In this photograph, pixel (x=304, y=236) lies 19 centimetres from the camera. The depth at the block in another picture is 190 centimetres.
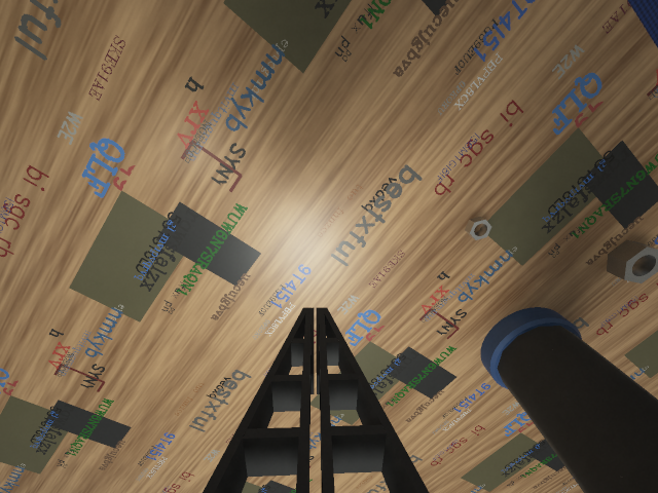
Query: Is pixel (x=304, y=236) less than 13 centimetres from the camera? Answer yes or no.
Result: No
